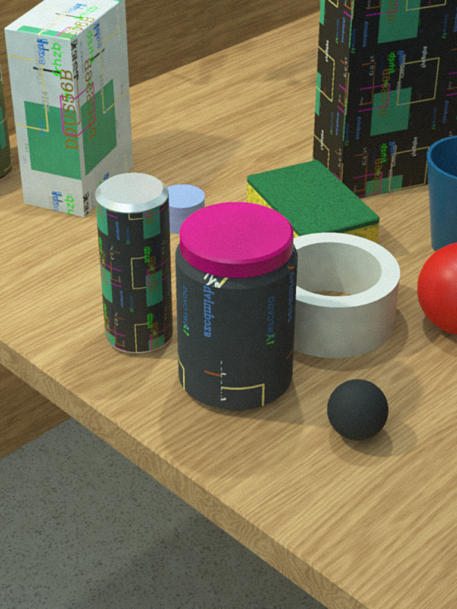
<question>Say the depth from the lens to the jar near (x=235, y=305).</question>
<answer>79.9 cm.</answer>
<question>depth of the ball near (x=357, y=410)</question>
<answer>80.9 cm.</answer>
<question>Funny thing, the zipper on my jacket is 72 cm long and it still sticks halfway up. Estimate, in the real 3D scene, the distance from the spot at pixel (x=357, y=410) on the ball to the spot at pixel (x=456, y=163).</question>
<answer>31.5 cm.</answer>
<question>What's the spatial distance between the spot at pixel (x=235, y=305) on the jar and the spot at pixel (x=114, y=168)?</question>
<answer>35.6 cm.</answer>
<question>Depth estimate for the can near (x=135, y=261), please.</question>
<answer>86.1 cm.</answer>
